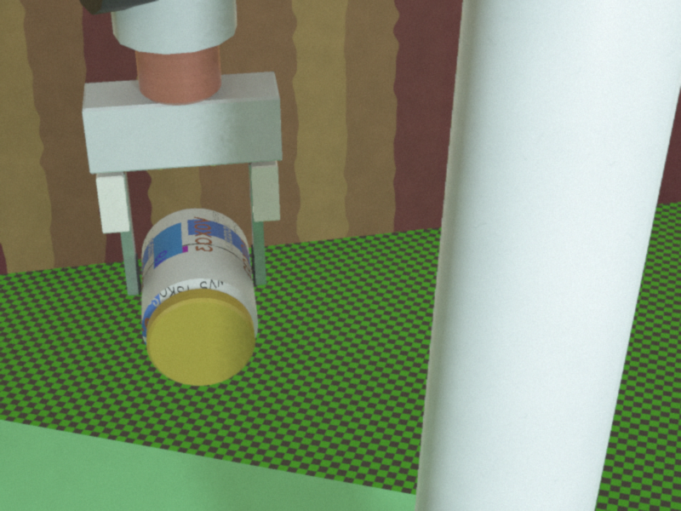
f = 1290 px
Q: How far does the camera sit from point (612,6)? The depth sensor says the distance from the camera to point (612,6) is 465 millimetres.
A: 465 millimetres
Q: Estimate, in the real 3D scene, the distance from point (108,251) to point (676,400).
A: Roughly 1526 millimetres
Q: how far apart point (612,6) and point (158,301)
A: Roughly 616 millimetres
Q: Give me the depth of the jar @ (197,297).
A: Roughly 1000 millimetres
